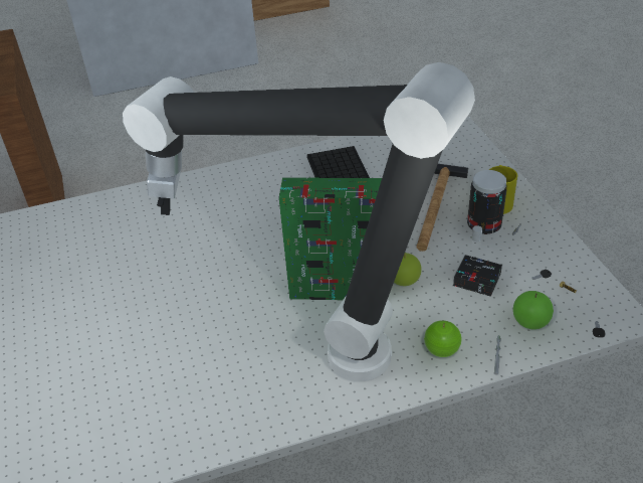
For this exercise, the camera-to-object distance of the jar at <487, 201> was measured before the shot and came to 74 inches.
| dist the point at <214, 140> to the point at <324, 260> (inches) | 83.4 |
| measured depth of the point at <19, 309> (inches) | 72.2 |
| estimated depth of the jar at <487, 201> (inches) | 74 |
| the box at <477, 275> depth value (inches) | 70.9 |
